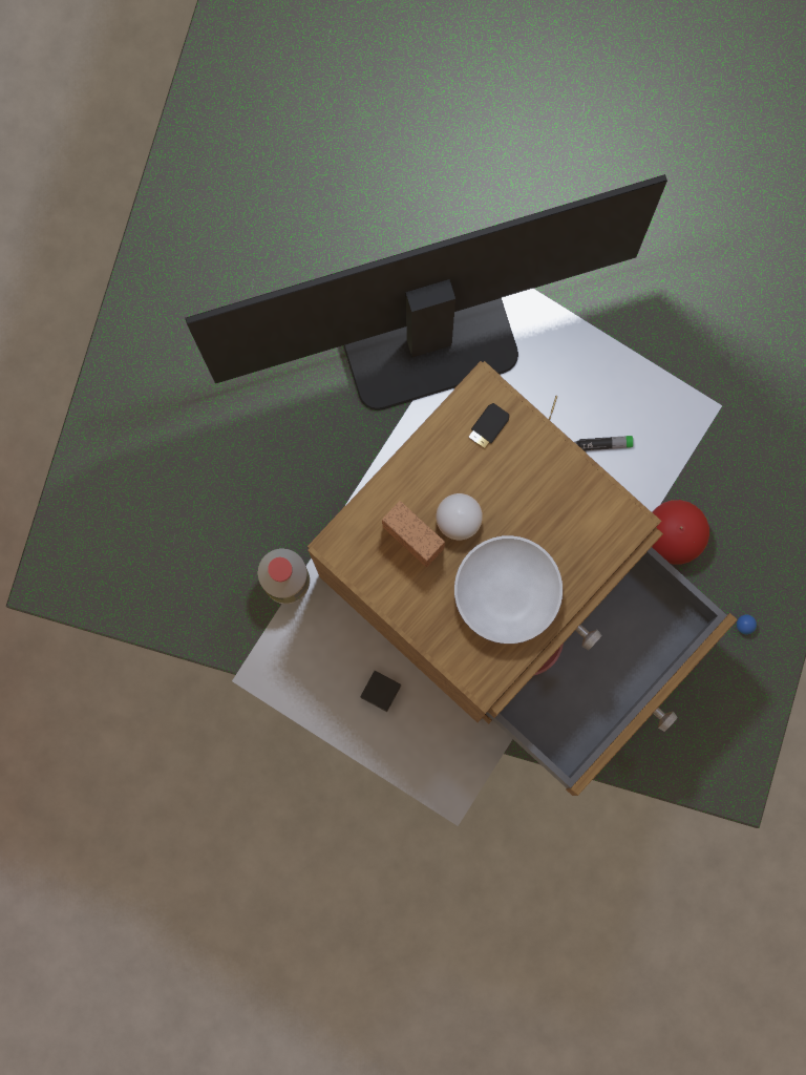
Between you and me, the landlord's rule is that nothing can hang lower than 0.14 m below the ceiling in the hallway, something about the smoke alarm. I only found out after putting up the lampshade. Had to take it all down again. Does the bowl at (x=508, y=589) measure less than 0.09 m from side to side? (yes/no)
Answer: No.
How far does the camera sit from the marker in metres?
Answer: About 2.85 m.
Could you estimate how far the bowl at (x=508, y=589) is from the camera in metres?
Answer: About 2.53 m.
